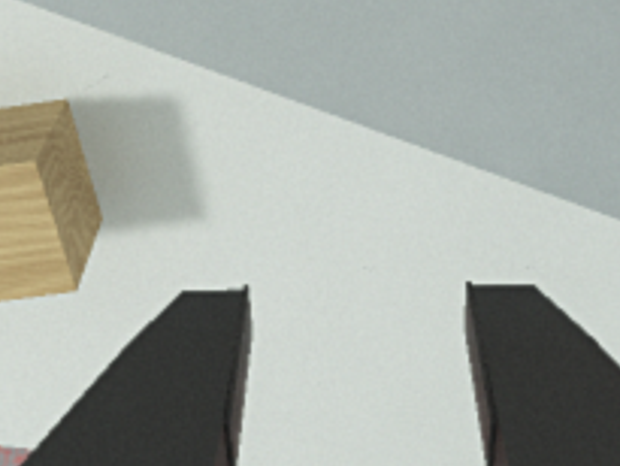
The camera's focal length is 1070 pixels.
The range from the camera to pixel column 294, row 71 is 44.6 cm.
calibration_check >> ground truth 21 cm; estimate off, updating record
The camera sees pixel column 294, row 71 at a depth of 21 cm.
